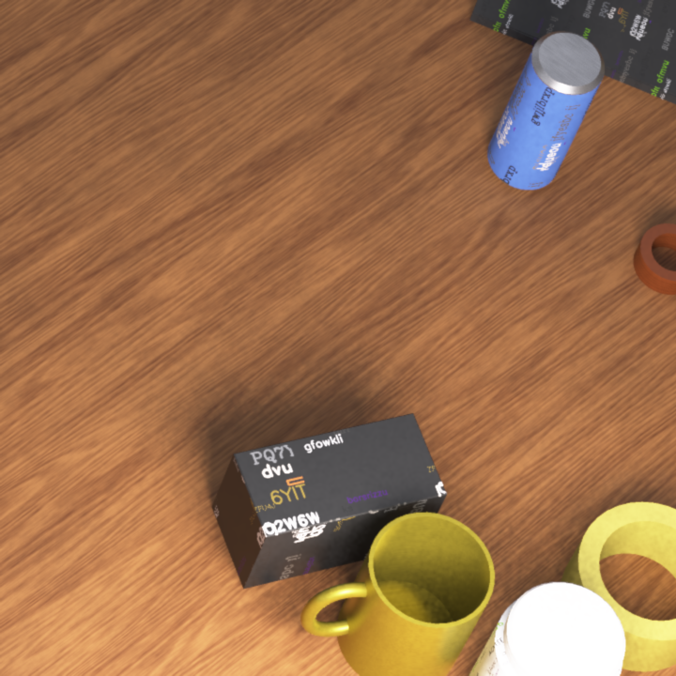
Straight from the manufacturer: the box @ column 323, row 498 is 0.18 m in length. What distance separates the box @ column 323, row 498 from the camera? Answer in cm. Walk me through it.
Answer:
Real size = 18.0 cm (as stated)
Edges: (219, 526), (437, 473)
Size in pixels = sqrt((437 - 219)^2 + (526 - 473)^2) = 224 px
Focal length ≈ 4240 px
Depth = focal length * real size / size in pixels = 4240 * 18.0 / 224 = 340.7 cm
